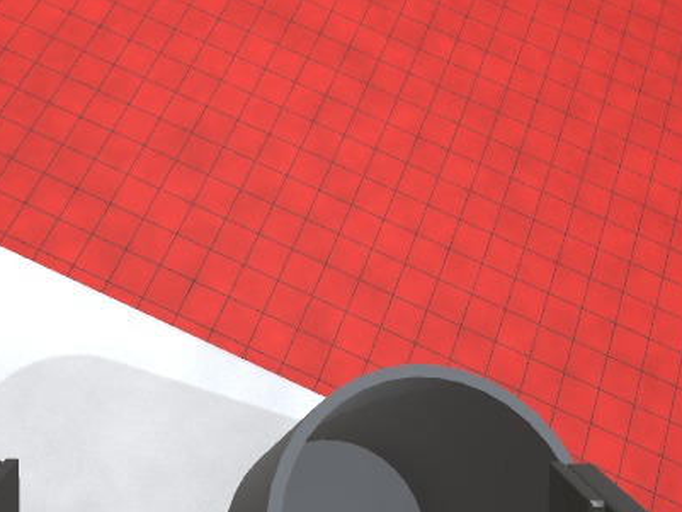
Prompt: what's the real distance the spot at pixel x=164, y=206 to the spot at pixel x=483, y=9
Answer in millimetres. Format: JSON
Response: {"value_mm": 679}

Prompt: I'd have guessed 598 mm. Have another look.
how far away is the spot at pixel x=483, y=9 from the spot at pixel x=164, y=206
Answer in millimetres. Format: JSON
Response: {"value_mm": 679}

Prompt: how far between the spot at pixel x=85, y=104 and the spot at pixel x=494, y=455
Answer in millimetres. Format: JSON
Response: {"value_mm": 1071}

